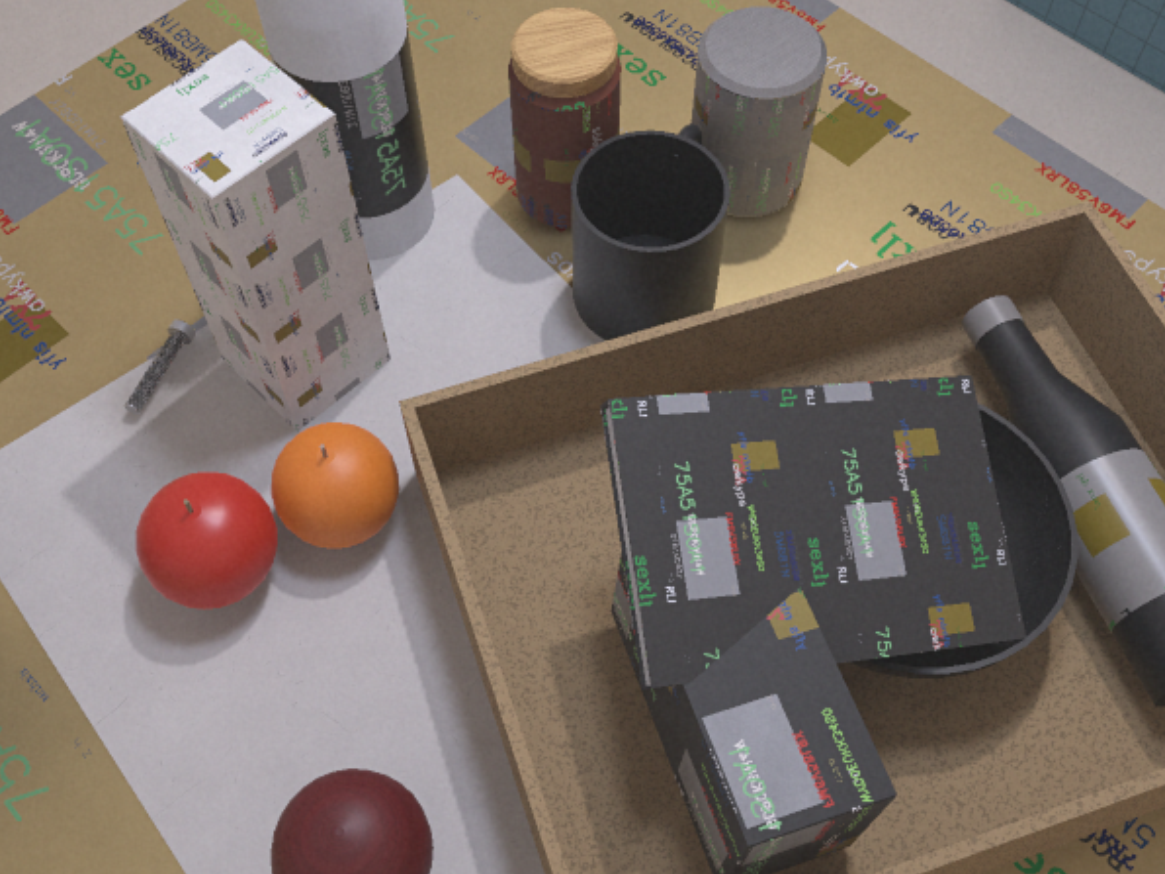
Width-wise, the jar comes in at 6 cm.
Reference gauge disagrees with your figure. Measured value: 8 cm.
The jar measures 8 cm across.
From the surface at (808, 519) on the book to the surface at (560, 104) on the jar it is 37 cm.
